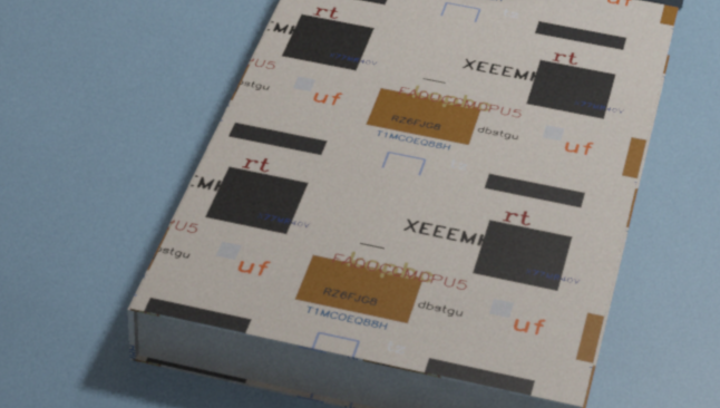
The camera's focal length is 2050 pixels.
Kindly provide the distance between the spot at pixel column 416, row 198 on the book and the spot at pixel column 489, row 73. ~7.6 cm
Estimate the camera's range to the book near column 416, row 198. ~69.8 cm
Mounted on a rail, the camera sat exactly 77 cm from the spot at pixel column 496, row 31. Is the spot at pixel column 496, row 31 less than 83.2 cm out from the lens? Yep
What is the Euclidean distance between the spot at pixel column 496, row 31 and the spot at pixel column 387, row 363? ~17.9 cm
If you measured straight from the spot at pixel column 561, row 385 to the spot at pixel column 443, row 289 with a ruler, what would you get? ~5.4 cm
